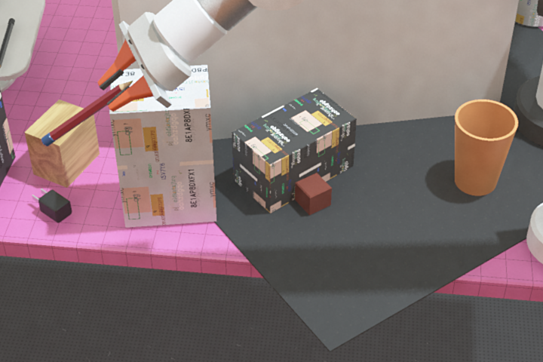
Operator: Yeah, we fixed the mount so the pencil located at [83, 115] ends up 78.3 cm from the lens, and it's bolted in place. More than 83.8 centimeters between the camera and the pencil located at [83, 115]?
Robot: No.
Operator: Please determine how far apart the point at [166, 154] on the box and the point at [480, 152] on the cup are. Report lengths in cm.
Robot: 28.3
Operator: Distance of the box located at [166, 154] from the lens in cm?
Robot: 92.7
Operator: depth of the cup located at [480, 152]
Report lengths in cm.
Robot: 96.7
